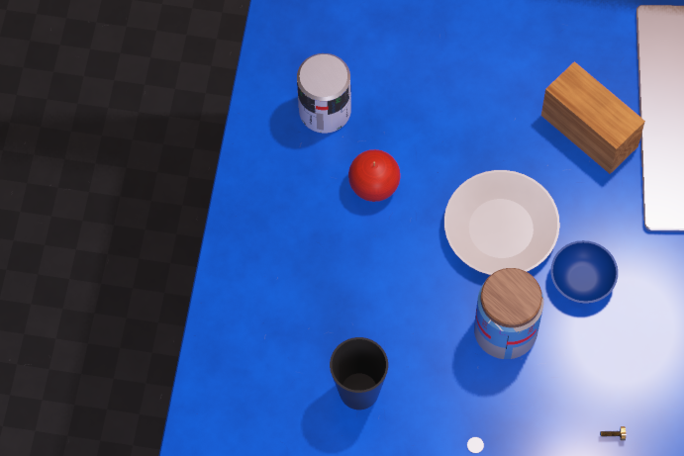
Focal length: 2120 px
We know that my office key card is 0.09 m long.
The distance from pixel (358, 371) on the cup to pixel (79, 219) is 0.98 m.
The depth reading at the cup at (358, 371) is 2.85 m.
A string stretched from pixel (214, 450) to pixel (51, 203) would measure 1 m.
